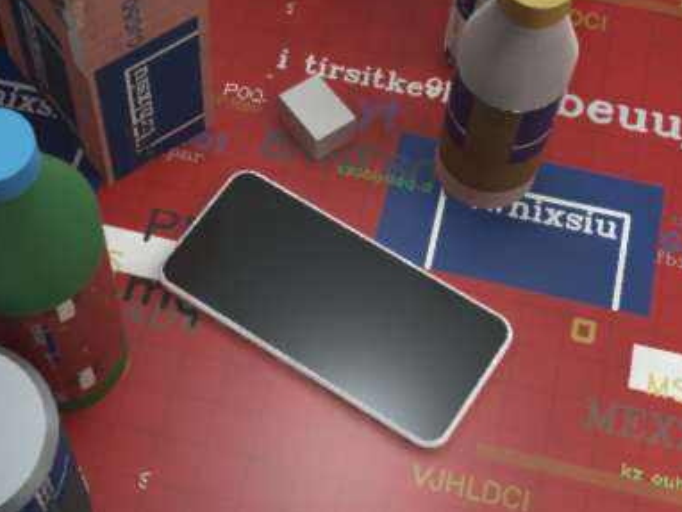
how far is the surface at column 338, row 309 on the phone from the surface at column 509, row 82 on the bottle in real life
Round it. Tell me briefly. approx 13 centimetres
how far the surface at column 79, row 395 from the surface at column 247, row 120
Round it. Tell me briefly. Estimated: 17 centimetres.
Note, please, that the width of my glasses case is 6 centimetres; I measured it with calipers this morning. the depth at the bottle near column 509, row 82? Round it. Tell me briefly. About 54 centimetres.
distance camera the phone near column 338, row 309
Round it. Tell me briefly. 59 centimetres or so.
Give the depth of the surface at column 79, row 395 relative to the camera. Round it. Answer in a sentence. The camera is 55 centimetres from the surface at column 79, row 395.
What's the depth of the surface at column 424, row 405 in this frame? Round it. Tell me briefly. Around 57 centimetres.
